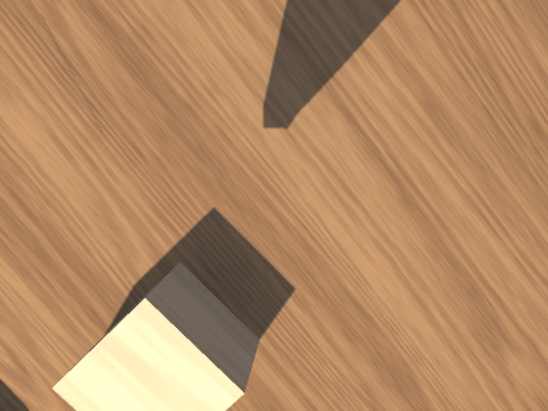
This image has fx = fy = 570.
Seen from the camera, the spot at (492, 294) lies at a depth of 7.1 inches.
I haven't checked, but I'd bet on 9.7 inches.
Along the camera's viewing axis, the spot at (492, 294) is 7.1 inches out.
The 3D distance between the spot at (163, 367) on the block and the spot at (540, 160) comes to 5 inches.
